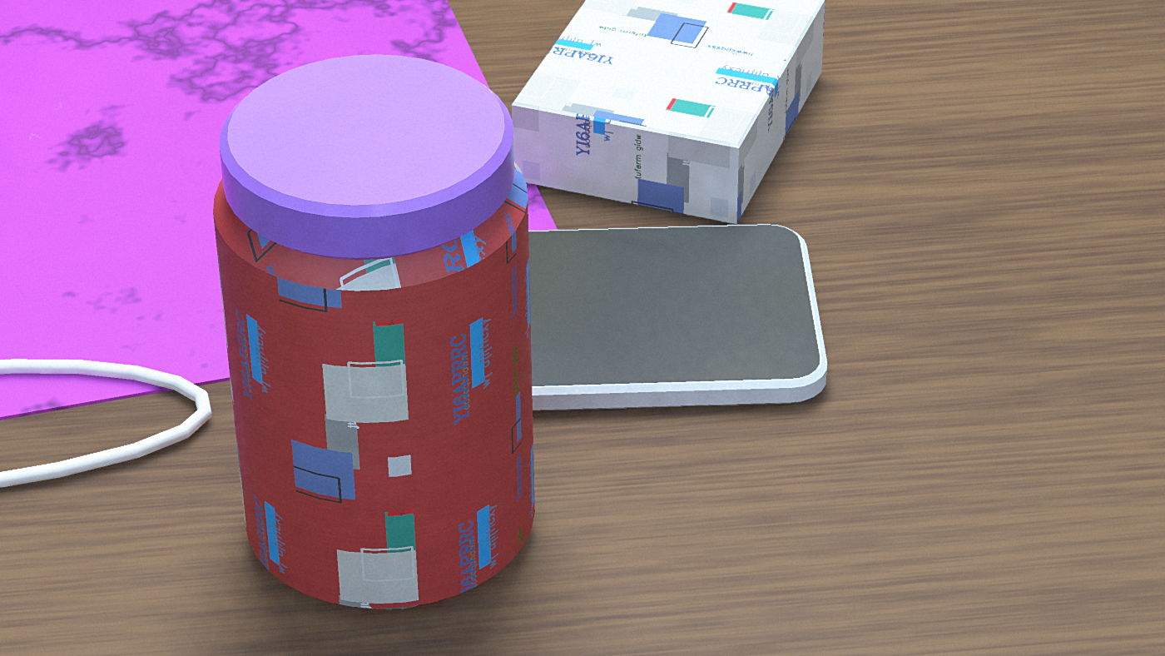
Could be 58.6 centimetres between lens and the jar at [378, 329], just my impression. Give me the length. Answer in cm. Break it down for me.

Distance from the camera: about 69.6 cm
Edge pixels: (364, 54), (386, 609)
Size in the image = sqrt((386 - 364)^2 + (609 - 54)^2) = 555 px
Focal length: about 2870 px
Physical size = distance from the camera * size in the image / focal length = 69.6 * 555 / 2870 = 13.5 cm
